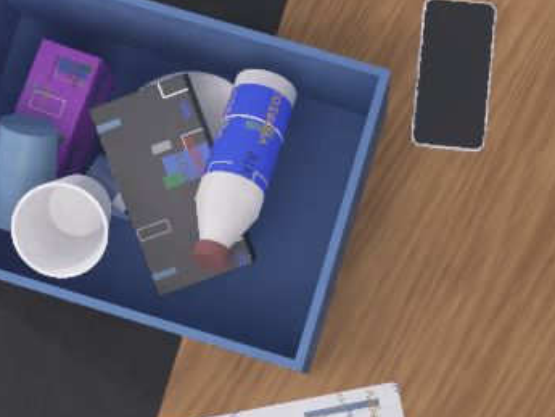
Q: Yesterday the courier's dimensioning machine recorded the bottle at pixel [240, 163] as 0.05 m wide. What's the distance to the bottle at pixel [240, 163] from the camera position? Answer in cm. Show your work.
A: Actual size = 5.0 cm (your figure)
Edges: (207, 160), (269, 180)
Size in pixels = √((269 − 207)² + (180 − 160)²) = 65 px
Focal length ≈ 1640 px
Distance from the camera = focal length × actual size / size in pixels = 1640 × 5.0 / 65 = 126.2 cm
